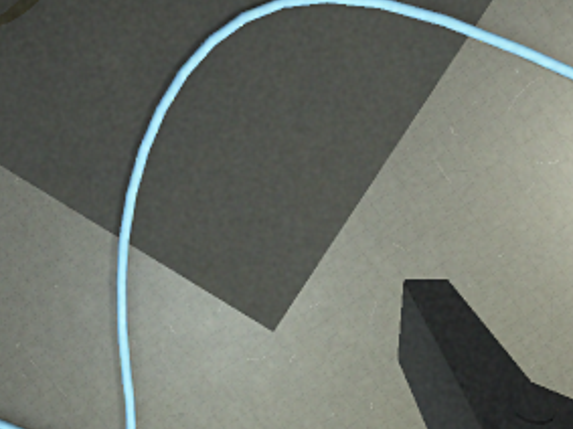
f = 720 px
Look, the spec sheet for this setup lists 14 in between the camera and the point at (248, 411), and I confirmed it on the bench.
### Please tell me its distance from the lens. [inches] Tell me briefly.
The z-distance from the camera to the point at (248, 411) is 14 in.

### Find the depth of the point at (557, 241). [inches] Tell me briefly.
The z-distance from the camera to the point at (557, 241) is 12.9 in.

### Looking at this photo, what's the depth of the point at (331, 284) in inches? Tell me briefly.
The point at (331, 284) is at a depth of 13.3 in.

